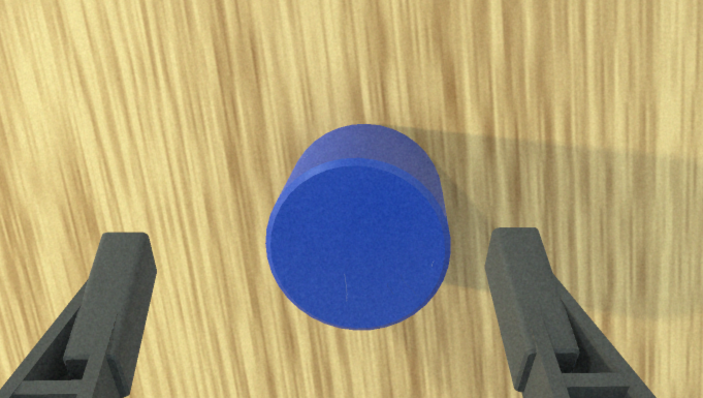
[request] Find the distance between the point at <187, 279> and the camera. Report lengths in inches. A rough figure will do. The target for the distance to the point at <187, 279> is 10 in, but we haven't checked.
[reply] 8 in
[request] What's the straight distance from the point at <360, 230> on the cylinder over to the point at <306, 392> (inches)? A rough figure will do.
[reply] 3 in
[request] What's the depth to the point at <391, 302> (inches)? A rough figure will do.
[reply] 7 in
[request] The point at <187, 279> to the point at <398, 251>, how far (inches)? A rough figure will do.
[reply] 3 in
